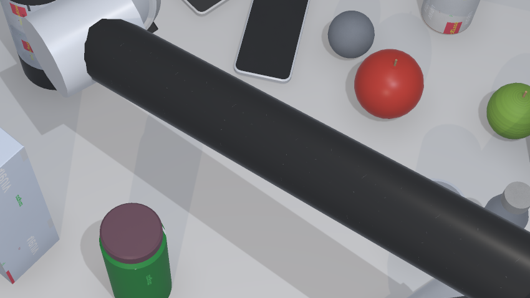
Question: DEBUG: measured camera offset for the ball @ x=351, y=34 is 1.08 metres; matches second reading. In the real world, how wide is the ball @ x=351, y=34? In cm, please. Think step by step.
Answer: Distance from the camera = 108.0 cm (given)
Edges: (328, 34), (374, 34)
Apparent size = 374 − 328 = 46 px
Focal length ≈ 900 px
True size = distance from the camera × apparent size / focal length = 108.0 × 46 / 900 = 5.5 cm
